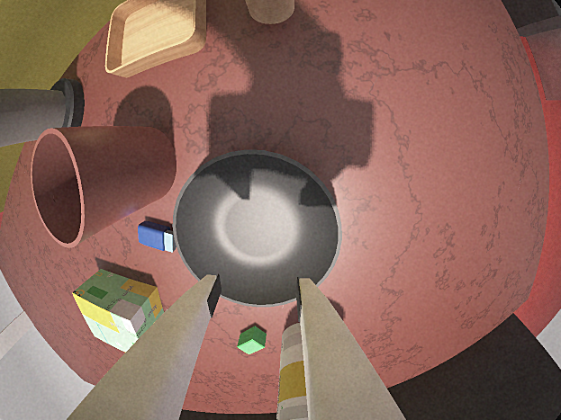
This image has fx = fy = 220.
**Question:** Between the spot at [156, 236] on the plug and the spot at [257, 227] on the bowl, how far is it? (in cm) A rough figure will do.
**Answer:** 10 centimetres

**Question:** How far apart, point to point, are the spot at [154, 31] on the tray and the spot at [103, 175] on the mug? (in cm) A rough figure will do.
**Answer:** 16 centimetres

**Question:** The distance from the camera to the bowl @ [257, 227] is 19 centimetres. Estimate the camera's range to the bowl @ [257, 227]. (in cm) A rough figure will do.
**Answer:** 19 centimetres

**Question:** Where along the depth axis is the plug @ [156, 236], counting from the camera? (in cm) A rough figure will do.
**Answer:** 18 centimetres

